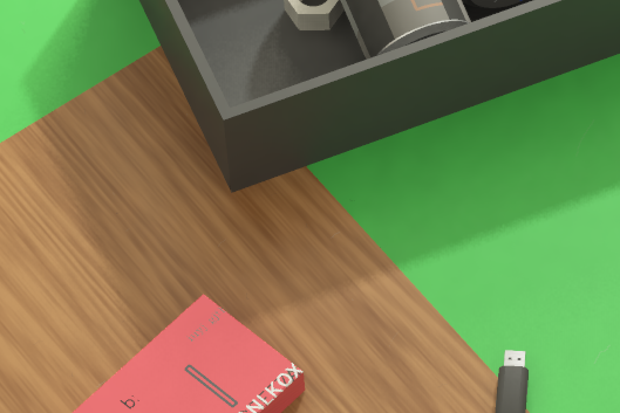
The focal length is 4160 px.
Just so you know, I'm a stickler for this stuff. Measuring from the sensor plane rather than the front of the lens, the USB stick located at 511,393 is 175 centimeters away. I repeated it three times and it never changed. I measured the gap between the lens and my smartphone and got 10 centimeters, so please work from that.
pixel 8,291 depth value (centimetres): 180
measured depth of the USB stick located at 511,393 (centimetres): 175
